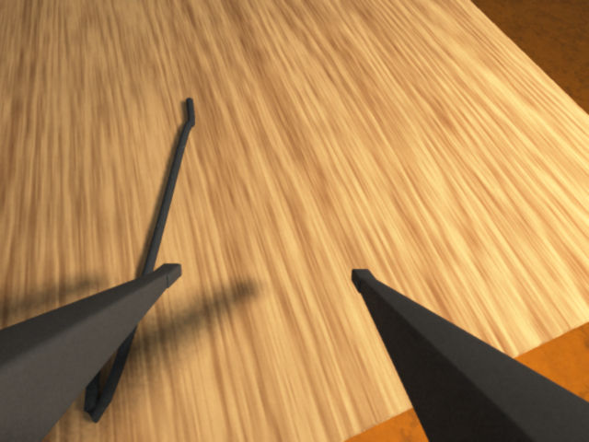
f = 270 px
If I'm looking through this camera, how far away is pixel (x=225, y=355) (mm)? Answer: ~178mm
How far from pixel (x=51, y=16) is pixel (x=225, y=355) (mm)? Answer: ~418mm
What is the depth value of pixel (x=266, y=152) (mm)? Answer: ~251mm
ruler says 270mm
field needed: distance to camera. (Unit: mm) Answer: 270mm
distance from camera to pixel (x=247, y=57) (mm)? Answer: ~328mm
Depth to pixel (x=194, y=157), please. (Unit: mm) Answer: ~260mm
